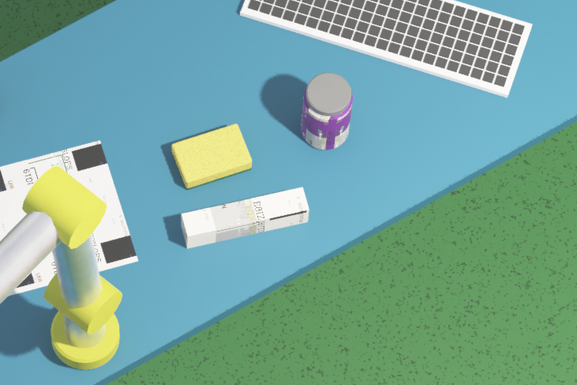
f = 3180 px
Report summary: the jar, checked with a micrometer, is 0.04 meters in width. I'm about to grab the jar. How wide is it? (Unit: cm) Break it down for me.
Real size = 4.0 cm (given)
Answer: 4.0 cm
